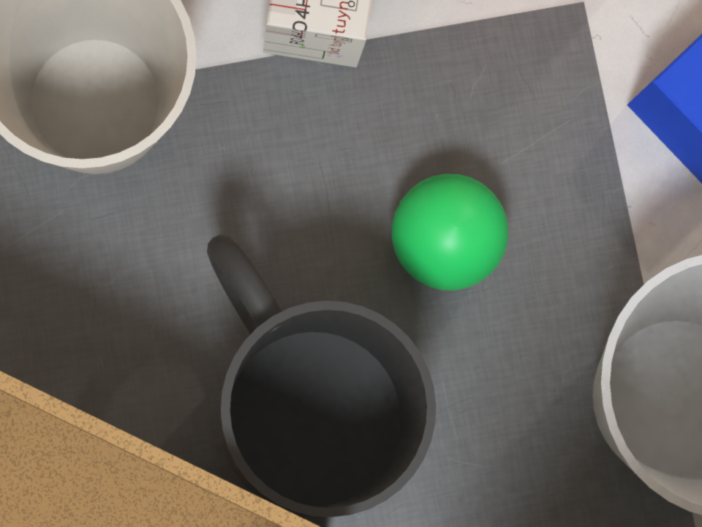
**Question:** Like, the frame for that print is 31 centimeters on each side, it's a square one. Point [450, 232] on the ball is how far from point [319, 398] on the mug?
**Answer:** approx. 8.2 centimeters

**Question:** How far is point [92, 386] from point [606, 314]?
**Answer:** approx. 19.5 centimeters

